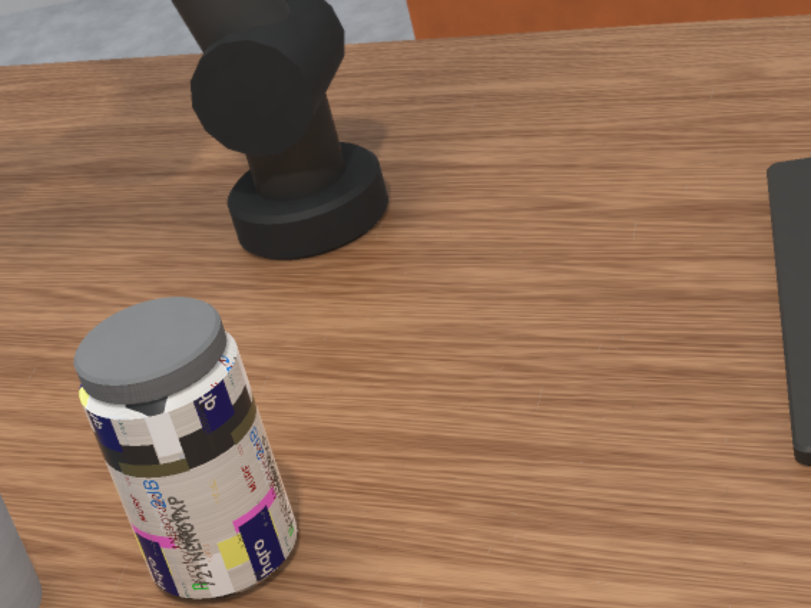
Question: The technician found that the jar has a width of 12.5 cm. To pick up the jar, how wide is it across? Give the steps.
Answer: Actual span = 12.5 cm (your figure)
No estimate is needed, so the answer is 12.5 cm.
